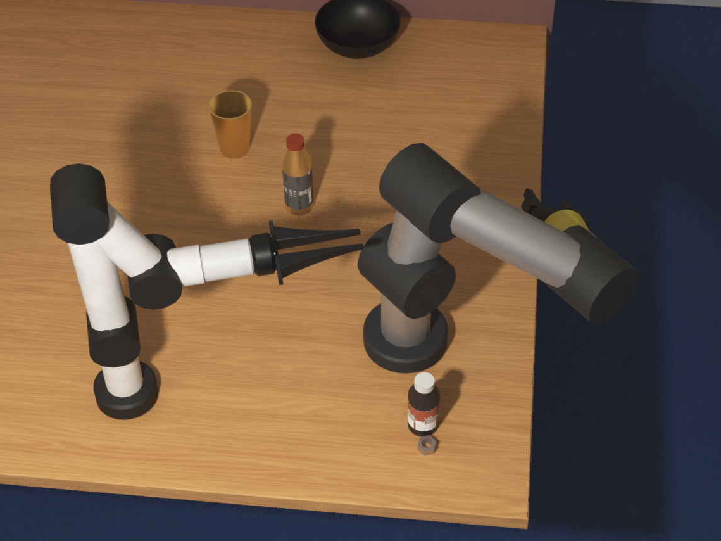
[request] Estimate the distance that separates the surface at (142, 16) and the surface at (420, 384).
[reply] 114 cm.
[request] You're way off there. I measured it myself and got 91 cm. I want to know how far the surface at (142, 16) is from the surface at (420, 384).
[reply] 91 cm.
